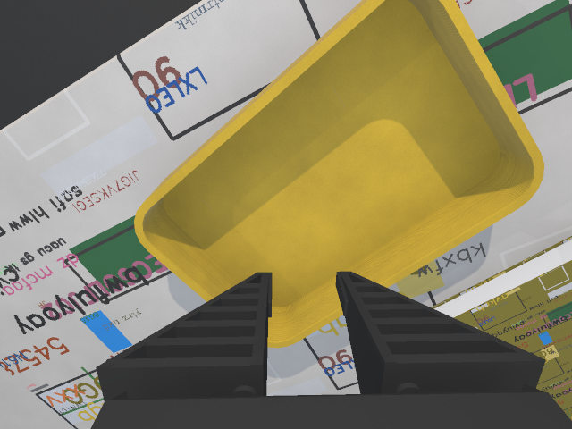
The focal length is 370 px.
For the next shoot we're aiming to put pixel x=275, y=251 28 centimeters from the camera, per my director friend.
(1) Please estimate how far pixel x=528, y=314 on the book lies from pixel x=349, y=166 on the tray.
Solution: approx. 16.4 centimeters
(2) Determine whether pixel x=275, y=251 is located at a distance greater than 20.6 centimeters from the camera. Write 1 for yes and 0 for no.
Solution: 1
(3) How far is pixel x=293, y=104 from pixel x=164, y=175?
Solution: approx. 9.4 centimeters
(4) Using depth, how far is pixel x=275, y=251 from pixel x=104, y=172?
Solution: approx. 12.4 centimeters
